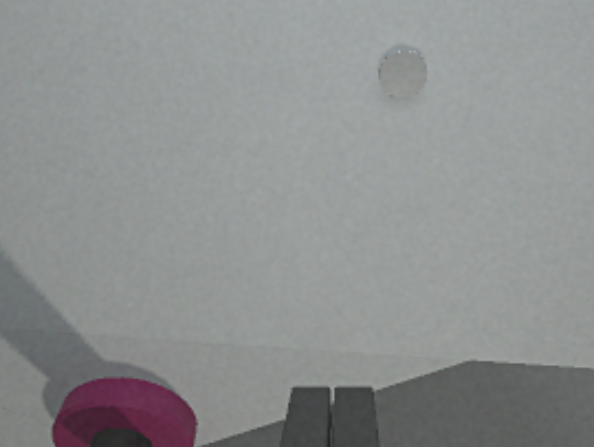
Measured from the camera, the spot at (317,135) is 28 cm away.
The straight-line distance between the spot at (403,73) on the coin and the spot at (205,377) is 23 cm.
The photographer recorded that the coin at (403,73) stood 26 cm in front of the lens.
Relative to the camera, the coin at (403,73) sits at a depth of 26 cm.
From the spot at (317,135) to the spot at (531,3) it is 11 cm.
